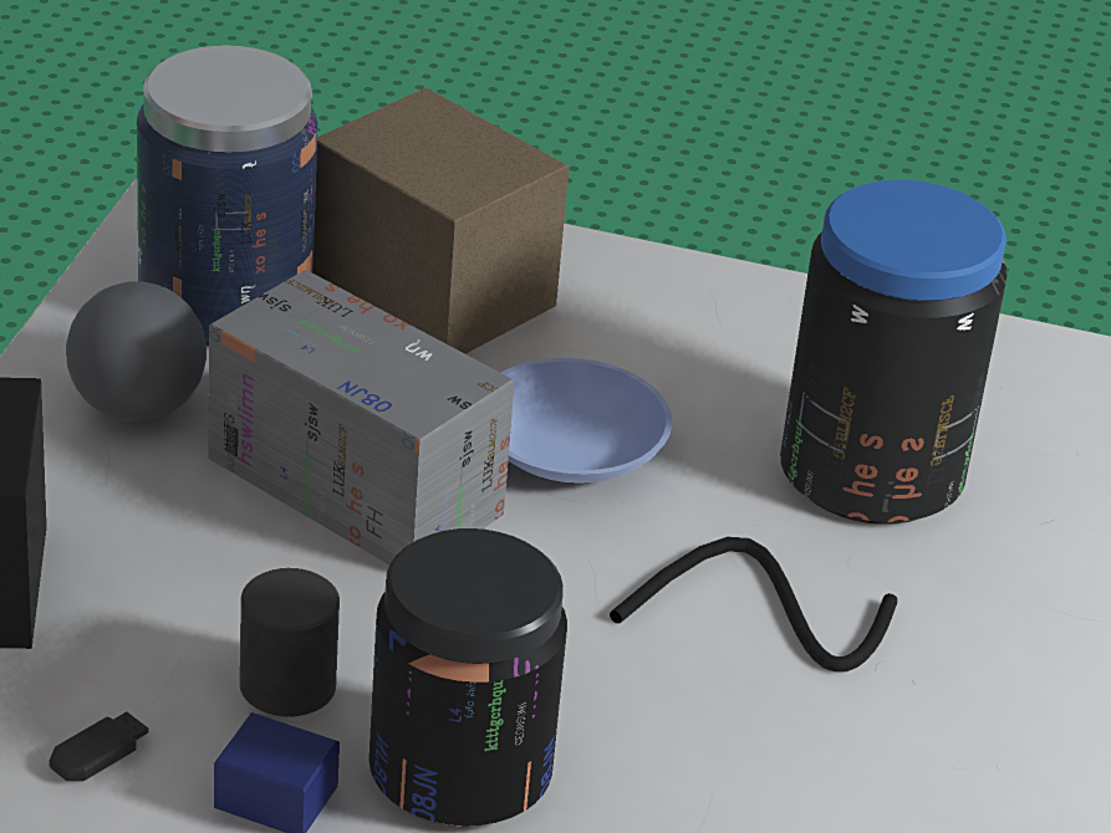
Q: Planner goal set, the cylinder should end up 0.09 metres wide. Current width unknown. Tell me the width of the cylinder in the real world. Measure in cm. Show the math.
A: Depth ≈ 125.5 cm
Edges: (240, 642), (337, 642)
Size in the image = 337 - 240 = 97 px
Focal length ≈ 3000 px
True size = depth * size in the image / focal length = 125.5 * 97 / 3000 = 4.1 cm
